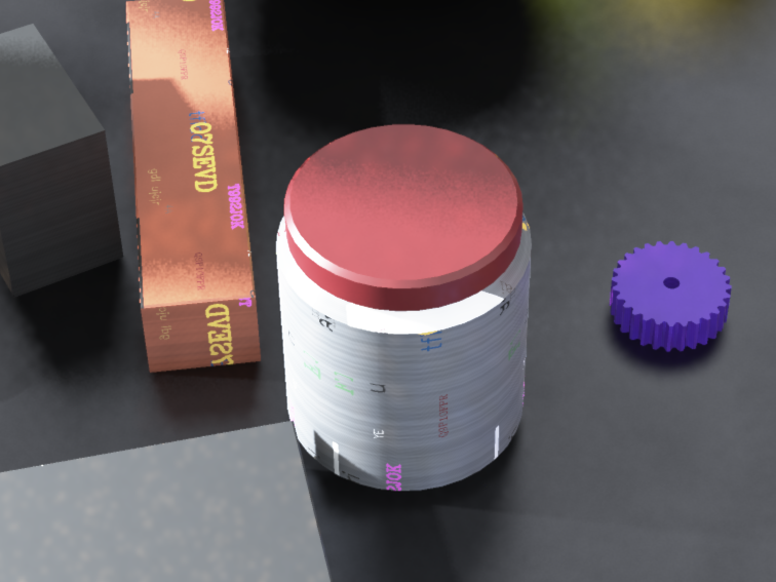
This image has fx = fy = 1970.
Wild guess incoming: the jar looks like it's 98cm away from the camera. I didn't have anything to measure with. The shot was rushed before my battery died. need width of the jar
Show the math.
Depth ≈ 69.0 cm
Edges: (280, 307), (528, 307)
Apparent size = 528 - 280 = 248 px
Real size = depth * apparent size / focal length = 69.0 * 248 / 1970 = 8.7 cm
